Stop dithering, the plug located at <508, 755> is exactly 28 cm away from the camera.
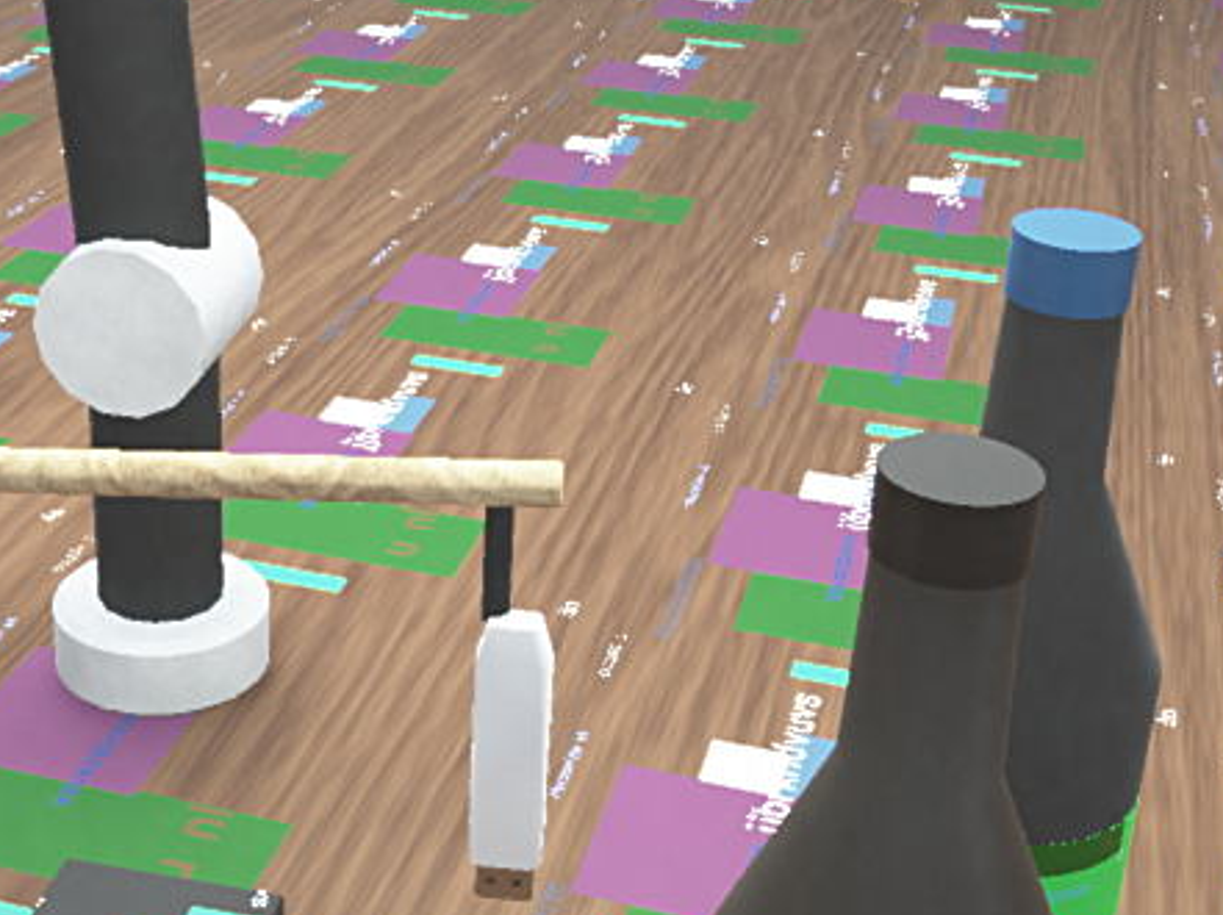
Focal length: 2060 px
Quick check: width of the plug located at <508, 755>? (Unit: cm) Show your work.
Depth ≈ 28.0 cm, as given
Edge pixels: (473, 753), (548, 757)
Size in pixels = √((548 − 473)² + (757 − 753)²) = 75 px
Real size = depth × size in pixels ÷ focal length = 28.0 × 75 ÷ 2060 = 1.0 cm
